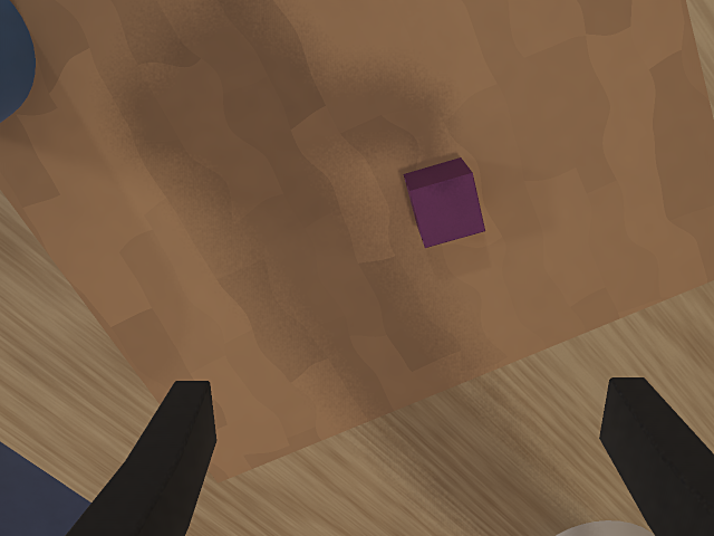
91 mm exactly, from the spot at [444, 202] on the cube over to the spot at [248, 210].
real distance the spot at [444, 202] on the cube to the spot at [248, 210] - 91 mm
